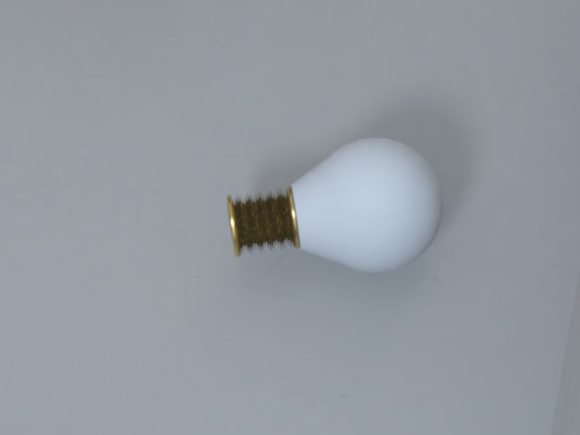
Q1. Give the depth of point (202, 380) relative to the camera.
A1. 34 centimeters.

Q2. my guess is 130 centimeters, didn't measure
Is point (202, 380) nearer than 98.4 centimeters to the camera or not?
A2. Yes.

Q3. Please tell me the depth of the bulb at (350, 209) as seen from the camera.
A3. 32.5 centimeters.

